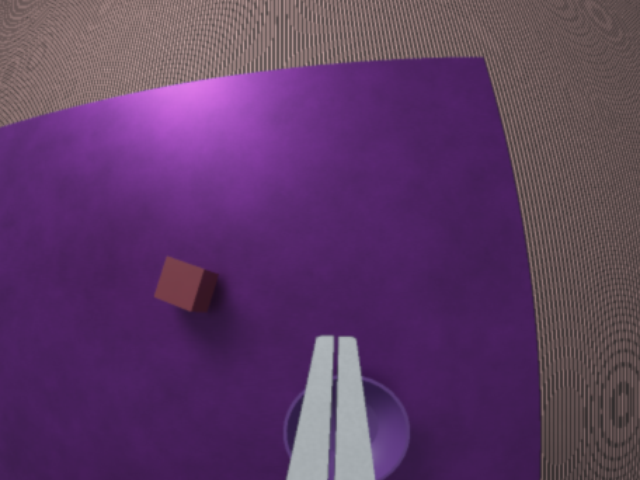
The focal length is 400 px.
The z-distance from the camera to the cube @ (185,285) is 36 centimetres.
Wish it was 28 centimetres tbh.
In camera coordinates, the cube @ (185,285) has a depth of 36 centimetres.
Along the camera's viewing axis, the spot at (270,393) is 37 centimetres out.
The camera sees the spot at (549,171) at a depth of 133 centimetres.
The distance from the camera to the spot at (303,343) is 38 centimetres.
